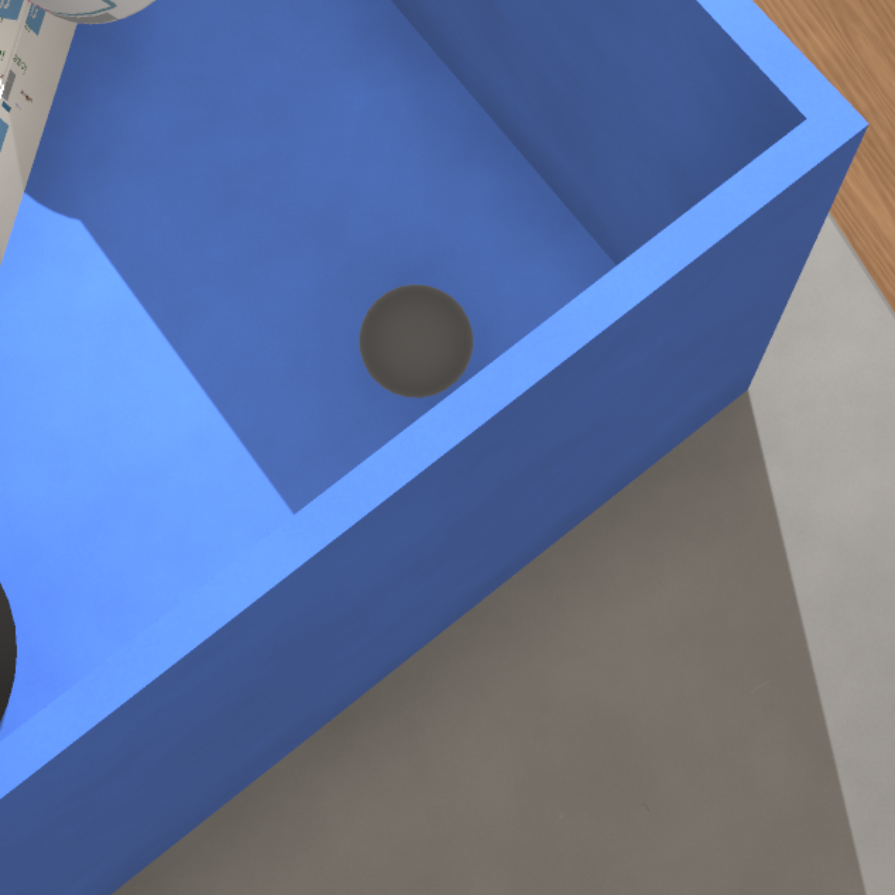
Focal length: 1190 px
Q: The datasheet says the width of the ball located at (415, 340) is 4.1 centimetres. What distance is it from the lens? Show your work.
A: Physical span ≈ 4.1 cm (your figure)
Opposite edges: (360, 341), (472, 341)
Apparent span = 472 - 360 = 112 px
Distance = focal length × physical span / apparent span = 1190 × 4.1 / 112 = 43.6 cm
